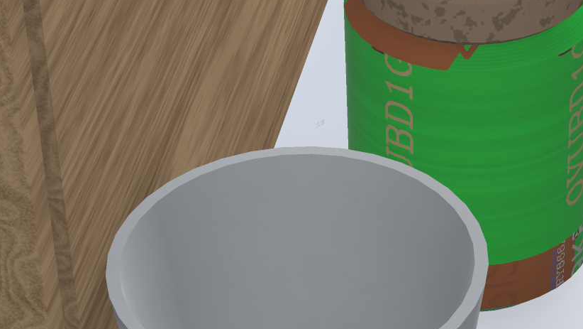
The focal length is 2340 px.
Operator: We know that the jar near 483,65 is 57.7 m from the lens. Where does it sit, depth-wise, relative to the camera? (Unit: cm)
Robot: That 57.7 m doesn't fit this picture. I'd estimate 57.7 cm.
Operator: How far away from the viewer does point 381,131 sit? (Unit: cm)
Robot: 60.2 cm
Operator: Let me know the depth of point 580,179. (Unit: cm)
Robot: 61.5 cm
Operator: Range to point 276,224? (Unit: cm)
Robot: 55.5 cm
